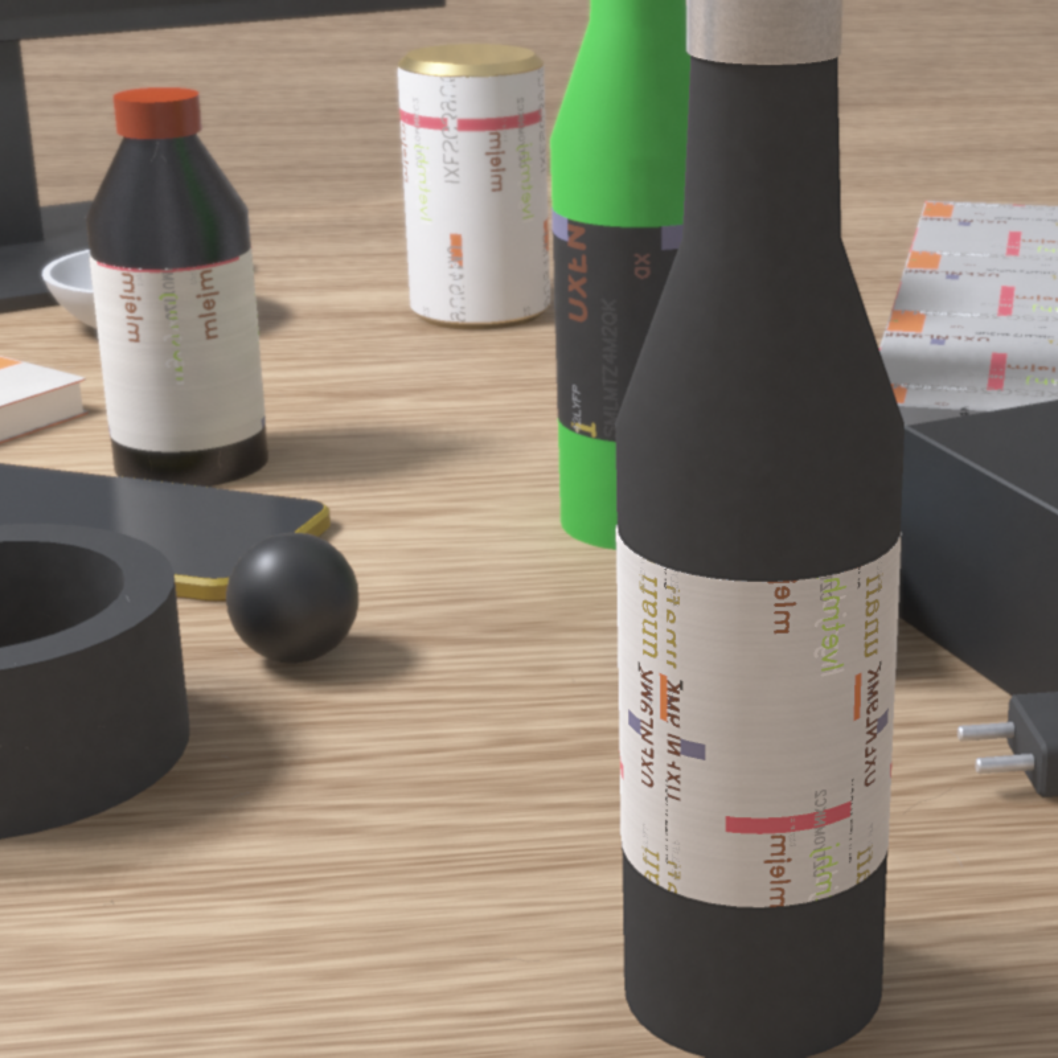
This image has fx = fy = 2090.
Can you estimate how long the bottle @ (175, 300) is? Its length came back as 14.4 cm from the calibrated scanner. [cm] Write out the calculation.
Real size ≈ 14.4 cm (from the question)
There's nothing to calculate: the length is 14.4 cm.
